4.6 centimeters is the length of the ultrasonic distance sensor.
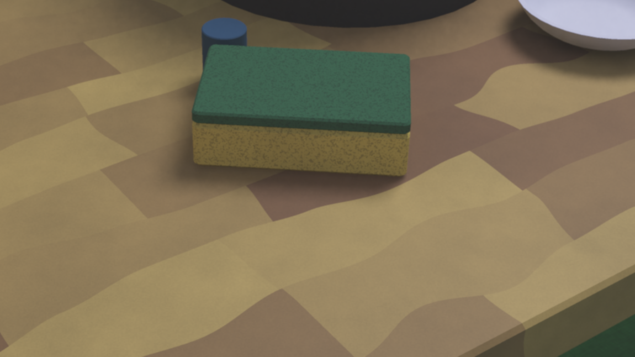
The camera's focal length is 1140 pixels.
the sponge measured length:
9.5 centimeters.
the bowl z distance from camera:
63.9 centimeters.
